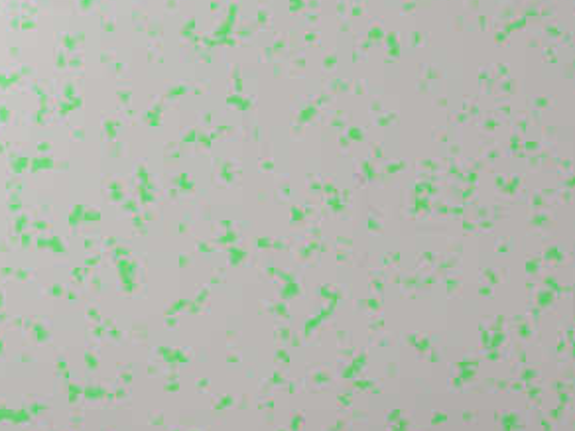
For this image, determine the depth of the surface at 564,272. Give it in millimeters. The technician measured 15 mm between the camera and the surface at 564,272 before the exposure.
That 15 mm doesn't fit this picture. I'd estimate 220 mm.
